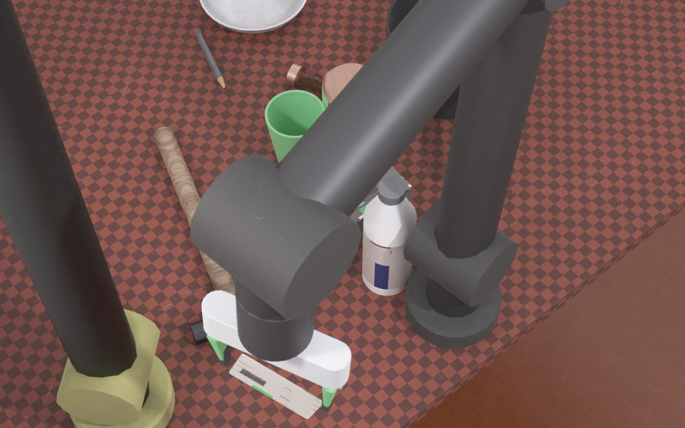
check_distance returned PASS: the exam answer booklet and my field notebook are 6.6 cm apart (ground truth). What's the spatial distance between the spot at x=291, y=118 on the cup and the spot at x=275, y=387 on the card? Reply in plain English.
Going straight from the spot at x=291, y=118 on the cup to the spot at x=275, y=387 on the card covers 51.1 cm.

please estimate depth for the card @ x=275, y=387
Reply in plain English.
The card @ x=275, y=387 sits 106.7 cm from the camera.

